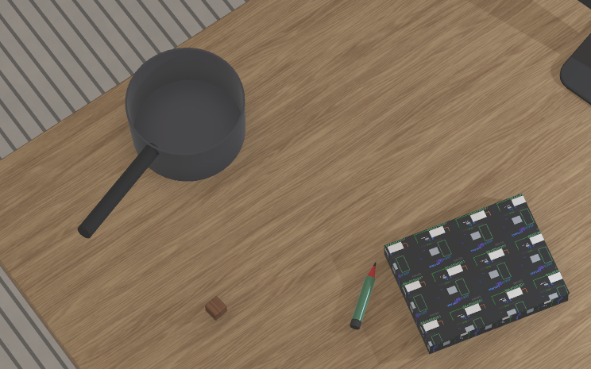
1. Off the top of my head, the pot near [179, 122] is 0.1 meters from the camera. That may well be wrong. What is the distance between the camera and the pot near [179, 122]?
3.91 meters
